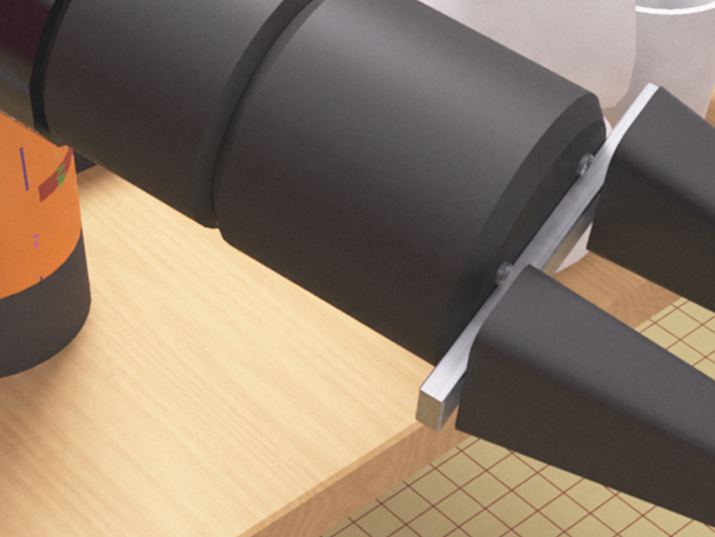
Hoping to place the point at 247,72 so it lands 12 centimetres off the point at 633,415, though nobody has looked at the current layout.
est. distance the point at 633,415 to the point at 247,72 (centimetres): 11
